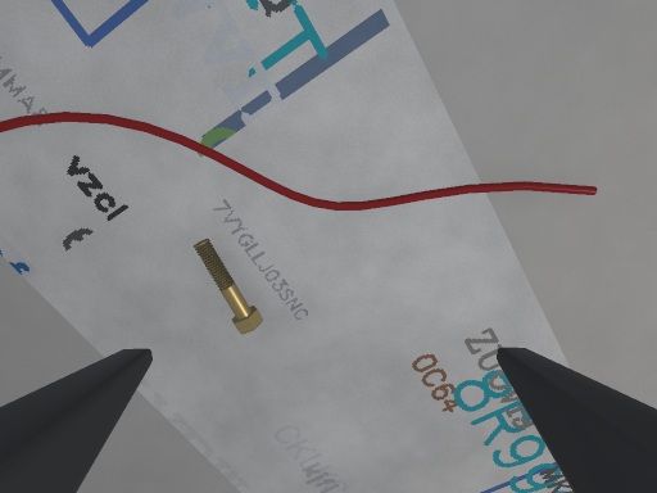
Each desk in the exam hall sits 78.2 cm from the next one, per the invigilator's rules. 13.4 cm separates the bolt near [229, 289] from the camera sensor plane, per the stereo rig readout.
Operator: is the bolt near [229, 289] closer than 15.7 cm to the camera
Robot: Yes.
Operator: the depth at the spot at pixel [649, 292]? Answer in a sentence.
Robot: The distance from the camera to the spot at pixel [649, 292] is 14.4 cm.
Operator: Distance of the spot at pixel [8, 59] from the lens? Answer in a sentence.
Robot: The spot at pixel [8, 59] has a depth from the camera of 11.5 cm.
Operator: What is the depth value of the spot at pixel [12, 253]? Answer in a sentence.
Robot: The camera is separated from the spot at pixel [12, 253] by 13.7 cm.
